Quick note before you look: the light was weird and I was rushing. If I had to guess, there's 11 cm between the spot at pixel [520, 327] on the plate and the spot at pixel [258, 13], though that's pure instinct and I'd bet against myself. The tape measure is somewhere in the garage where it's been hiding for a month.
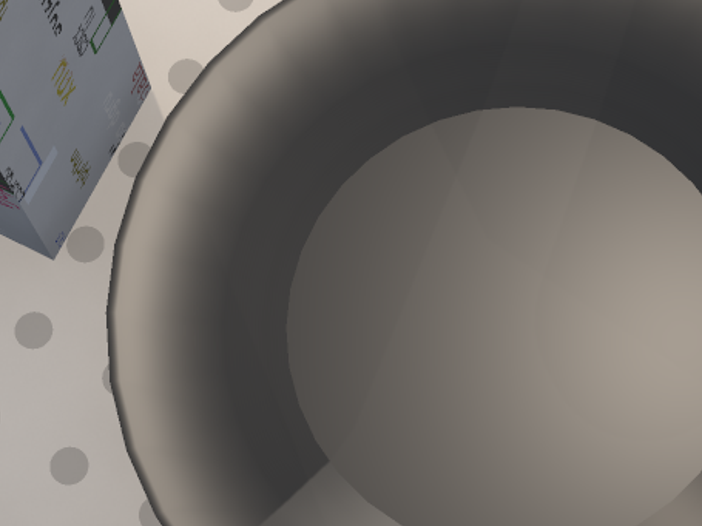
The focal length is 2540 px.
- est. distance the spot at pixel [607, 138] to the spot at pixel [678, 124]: 2 cm
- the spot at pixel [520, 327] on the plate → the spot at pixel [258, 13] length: 13 cm
